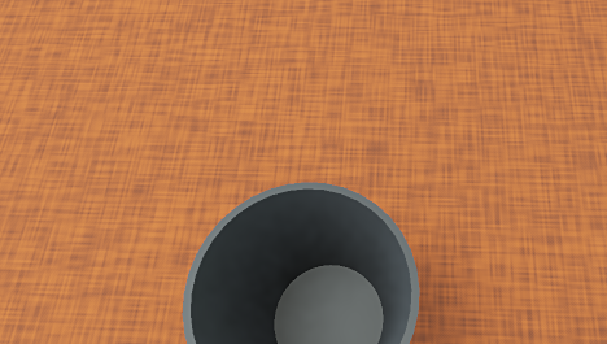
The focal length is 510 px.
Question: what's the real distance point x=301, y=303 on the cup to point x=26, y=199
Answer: 18 cm

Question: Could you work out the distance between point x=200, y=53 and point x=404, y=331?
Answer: 24.3 cm

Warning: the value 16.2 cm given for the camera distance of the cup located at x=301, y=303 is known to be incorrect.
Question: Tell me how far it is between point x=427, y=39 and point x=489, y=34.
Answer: 4.2 cm

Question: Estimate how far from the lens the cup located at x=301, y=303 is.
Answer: 27.2 cm

